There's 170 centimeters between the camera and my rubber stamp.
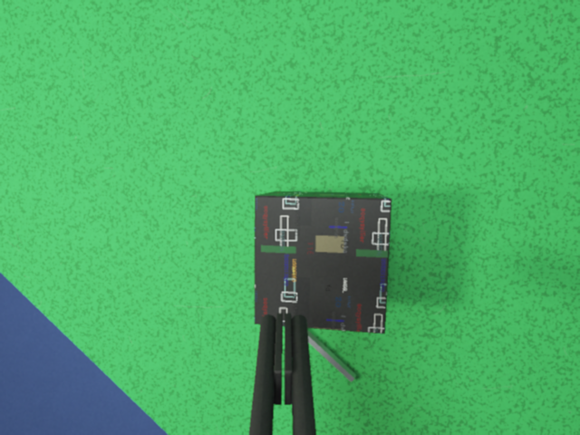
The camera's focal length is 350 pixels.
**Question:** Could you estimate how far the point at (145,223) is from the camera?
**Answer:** 27.3 centimeters

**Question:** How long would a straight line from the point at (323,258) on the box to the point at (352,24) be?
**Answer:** 16.2 centimeters

